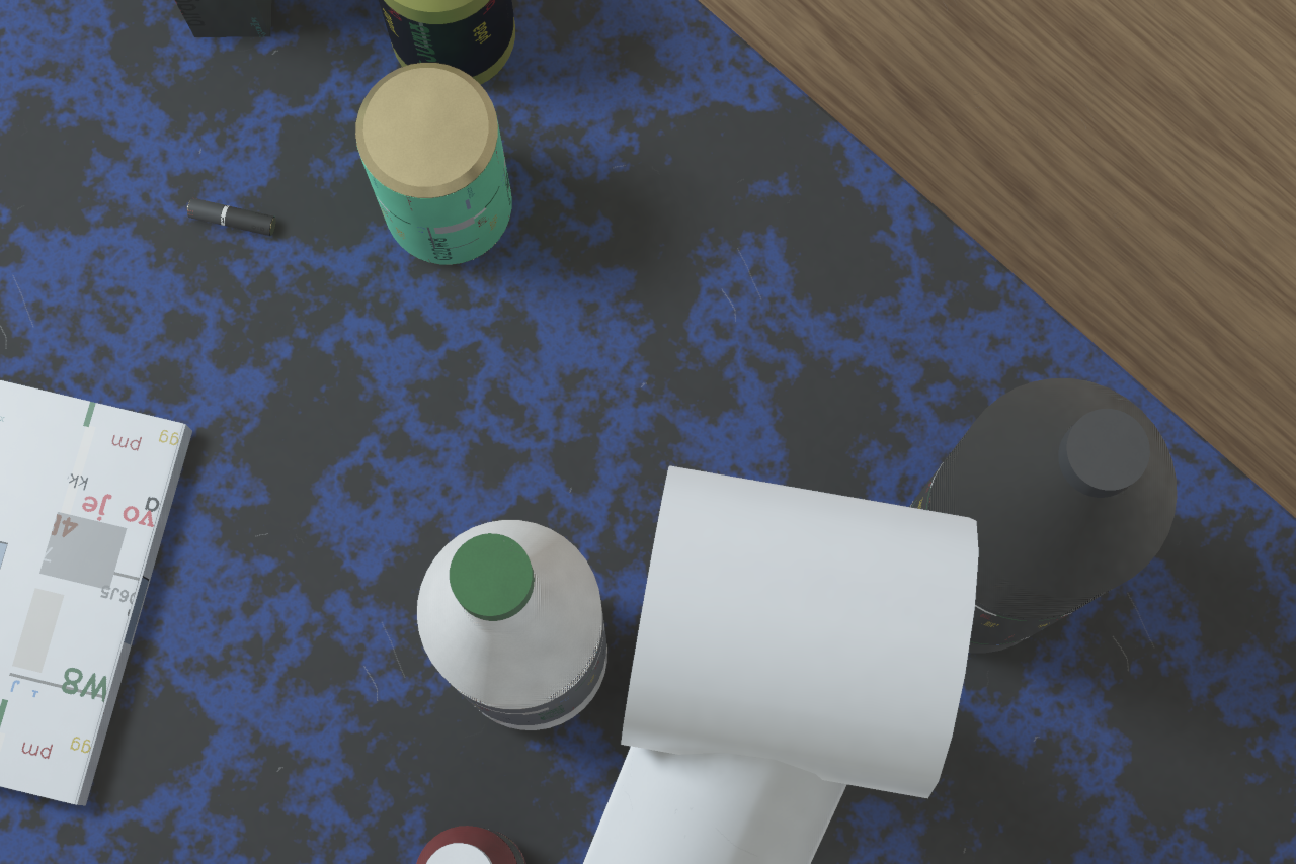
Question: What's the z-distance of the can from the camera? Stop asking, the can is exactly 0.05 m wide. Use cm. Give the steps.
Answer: Actual size ≈ 5.0 cm (your figure)
Edges: (372, 185), (502, 142)
Size in the image = √((502 − 372)² + (185 − 142)²) = 137 px
Focal length ≈ 2160 px
Distance from the camera = focal length × actual size ÷ size in the image = 2160 × 5.0 ÷ 137 = 78.8 cm
